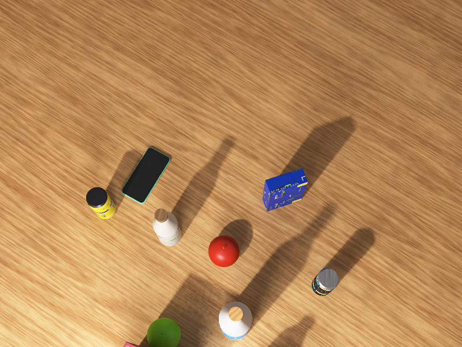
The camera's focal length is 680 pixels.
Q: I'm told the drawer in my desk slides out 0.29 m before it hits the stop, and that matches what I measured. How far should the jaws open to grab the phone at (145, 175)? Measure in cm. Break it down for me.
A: Distance ≈ 181.0 cm
Edges: (134, 168), (157, 182)
Apparent size = √((157 − 134)² + (182 − 168)²) = 27 px
Actual size = distance × apparent size / focal length = 181.0 × 27 / 680 = 7.2 cm
